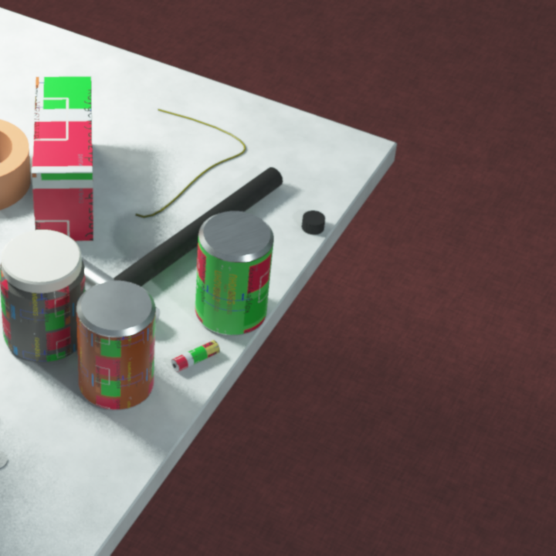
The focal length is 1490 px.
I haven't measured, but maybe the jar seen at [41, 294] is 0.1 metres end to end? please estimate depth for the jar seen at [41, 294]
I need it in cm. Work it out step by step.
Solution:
True size ≈ 12.9 cm
Endpoints: (40, 230), (44, 360)
Apparent size = √((44 − 40)² + (360 − 230)²) = 130 px
Distance from the camera = focal length × true size / apparent size = 1490 × 12.9 / 130 = 147.9 cm
